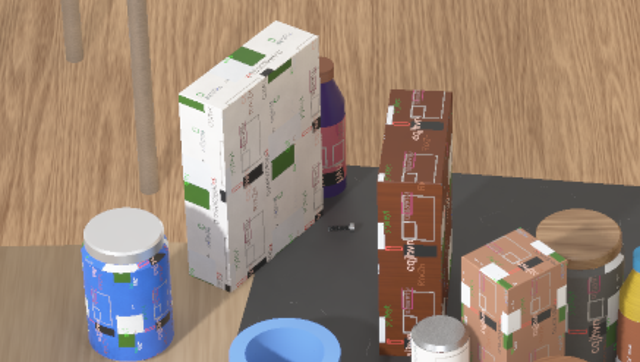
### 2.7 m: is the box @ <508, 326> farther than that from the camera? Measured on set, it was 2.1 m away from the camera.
no

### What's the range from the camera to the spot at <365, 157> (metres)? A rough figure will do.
3.5 m

